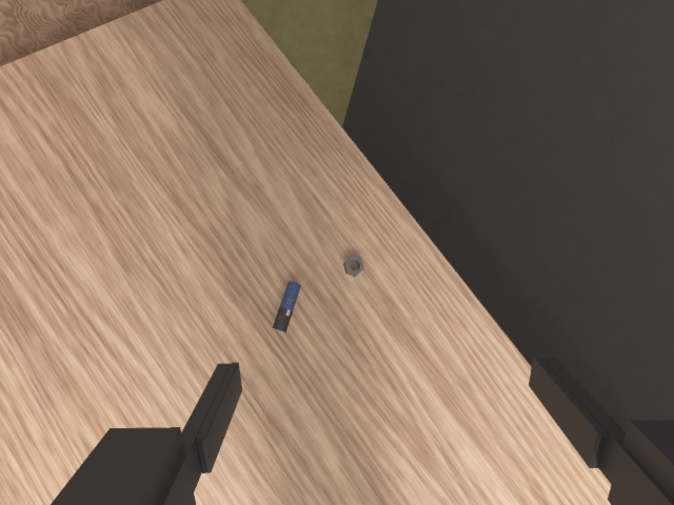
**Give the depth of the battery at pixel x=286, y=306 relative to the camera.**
The camera is 36.2 centimetres from the battery at pixel x=286, y=306.

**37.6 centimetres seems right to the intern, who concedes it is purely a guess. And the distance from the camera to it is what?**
The depth is 36.2 centimetres.

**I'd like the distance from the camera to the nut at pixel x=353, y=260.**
The depth is 39.3 centimetres.

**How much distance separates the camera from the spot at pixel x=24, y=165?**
Somewhere near 37.3 centimetres.

